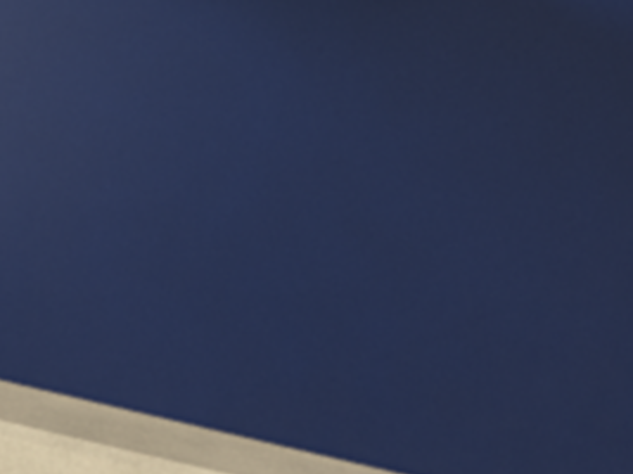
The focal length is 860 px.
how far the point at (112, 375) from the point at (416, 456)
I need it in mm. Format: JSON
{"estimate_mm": 362}
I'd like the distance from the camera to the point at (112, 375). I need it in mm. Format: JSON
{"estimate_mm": 992}
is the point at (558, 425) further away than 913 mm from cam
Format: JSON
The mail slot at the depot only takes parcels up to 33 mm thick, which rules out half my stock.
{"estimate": true}
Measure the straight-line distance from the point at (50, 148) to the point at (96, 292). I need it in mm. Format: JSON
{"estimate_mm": 177}
